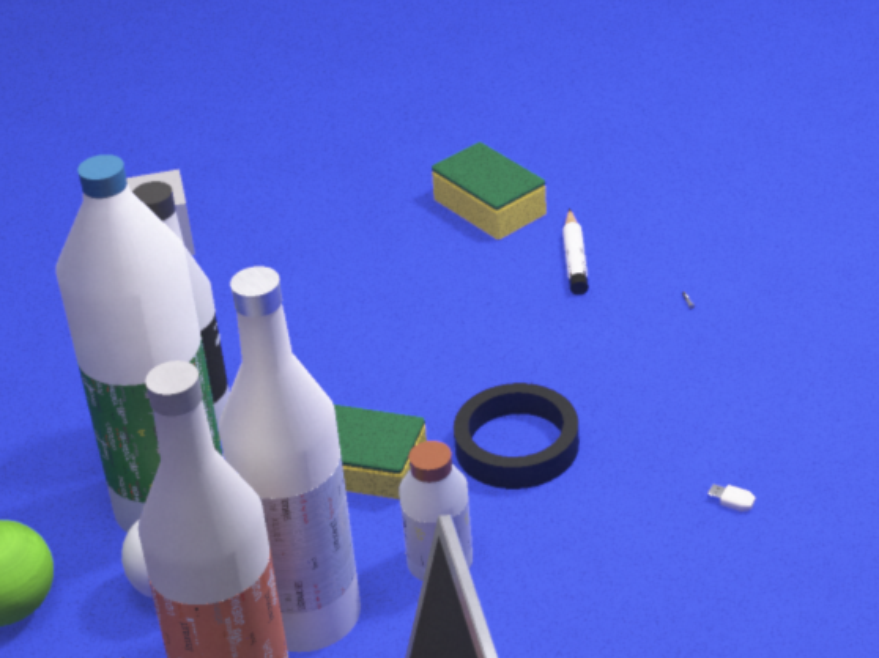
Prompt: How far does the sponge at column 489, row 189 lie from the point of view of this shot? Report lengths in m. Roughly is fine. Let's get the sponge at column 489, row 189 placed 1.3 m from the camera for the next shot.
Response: 1.7 m.

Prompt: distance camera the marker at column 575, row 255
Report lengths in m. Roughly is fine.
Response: 1.6 m.

